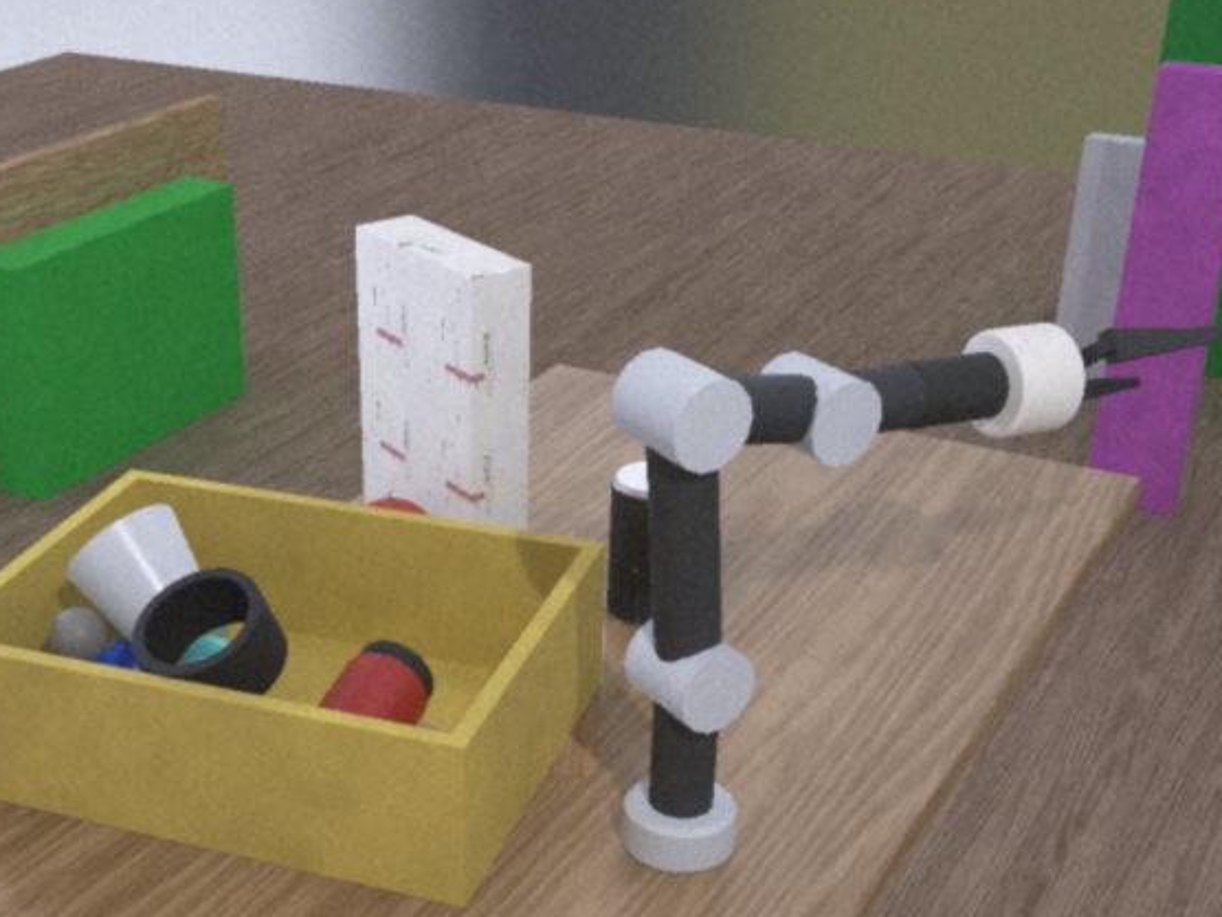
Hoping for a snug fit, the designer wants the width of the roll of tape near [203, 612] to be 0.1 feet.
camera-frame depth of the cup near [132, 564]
4.2 feet
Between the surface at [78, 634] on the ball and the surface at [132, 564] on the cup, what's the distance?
0.2 feet
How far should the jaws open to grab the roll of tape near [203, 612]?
0.3 feet
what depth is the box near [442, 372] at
4.9 feet
